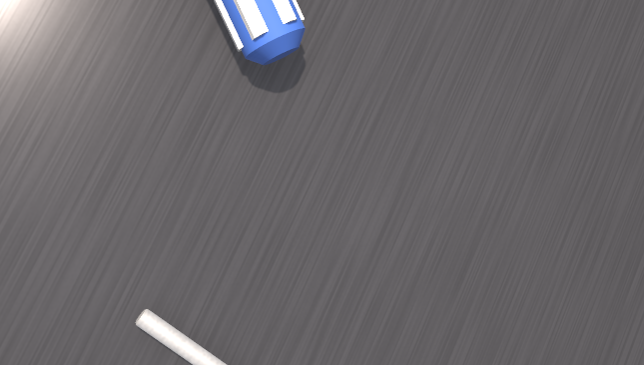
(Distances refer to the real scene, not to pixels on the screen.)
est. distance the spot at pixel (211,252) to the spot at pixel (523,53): 9.9 cm.
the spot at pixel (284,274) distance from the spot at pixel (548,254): 7.4 cm.
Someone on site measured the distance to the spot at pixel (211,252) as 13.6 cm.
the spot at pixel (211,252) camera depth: 13.6 cm.
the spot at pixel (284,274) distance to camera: 14.2 cm.
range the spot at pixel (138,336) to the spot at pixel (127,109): 5 cm.
